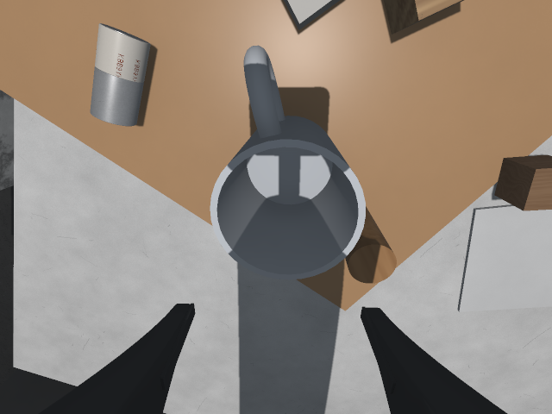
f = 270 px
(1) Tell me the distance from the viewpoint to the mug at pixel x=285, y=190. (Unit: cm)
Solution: 19.8 cm.
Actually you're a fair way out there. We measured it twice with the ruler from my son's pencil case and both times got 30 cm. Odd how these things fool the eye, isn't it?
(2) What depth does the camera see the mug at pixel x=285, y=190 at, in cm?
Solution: 30 cm.
